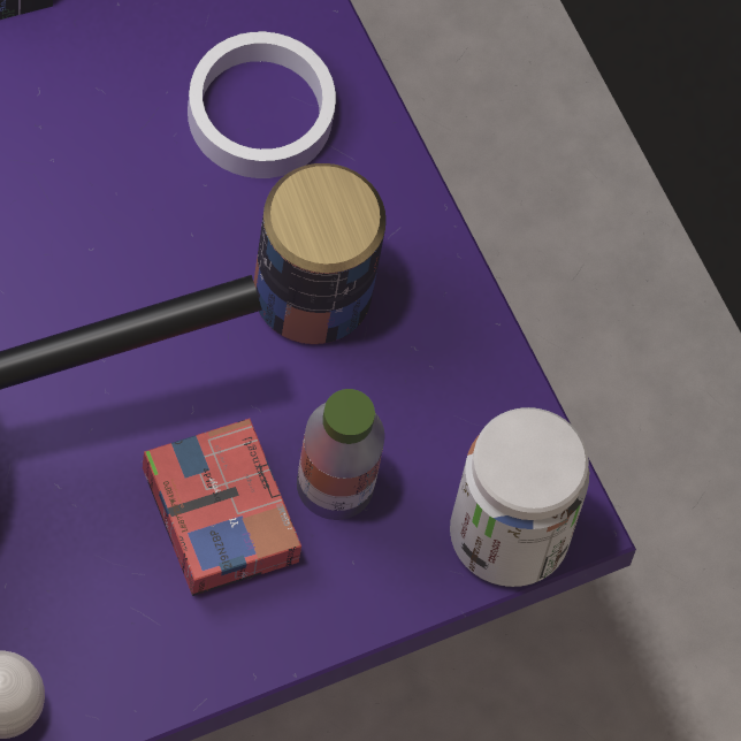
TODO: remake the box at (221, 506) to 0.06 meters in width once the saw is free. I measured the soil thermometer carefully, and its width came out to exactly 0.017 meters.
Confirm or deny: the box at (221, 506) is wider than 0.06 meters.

Yes

